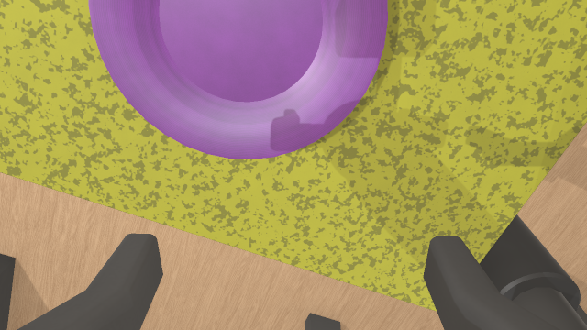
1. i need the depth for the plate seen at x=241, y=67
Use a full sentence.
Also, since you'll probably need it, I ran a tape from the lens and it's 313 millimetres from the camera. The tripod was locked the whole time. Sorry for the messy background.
Seen from the camera, the plate seen at x=241, y=67 lies at a depth of 313 millimetres.
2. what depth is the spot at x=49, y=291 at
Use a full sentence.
The range from the camera to the spot at x=49, y=291 is 1584 millimetres.
